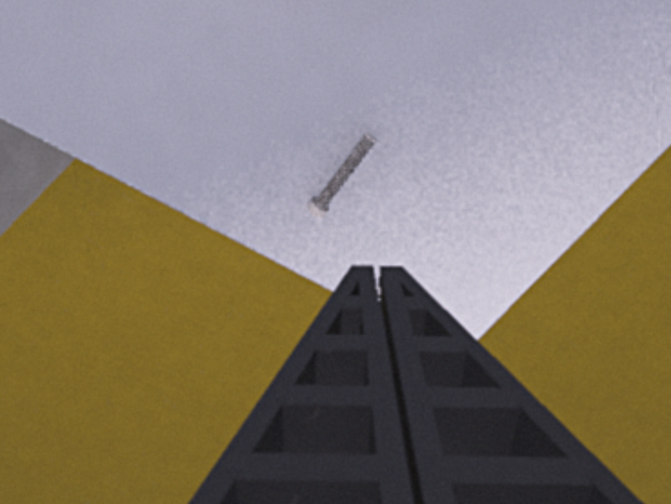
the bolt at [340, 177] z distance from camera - 0.236 metres.
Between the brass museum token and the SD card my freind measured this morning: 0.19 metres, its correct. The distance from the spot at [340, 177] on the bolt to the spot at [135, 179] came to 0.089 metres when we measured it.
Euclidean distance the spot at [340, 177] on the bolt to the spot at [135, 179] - 0.089 metres.
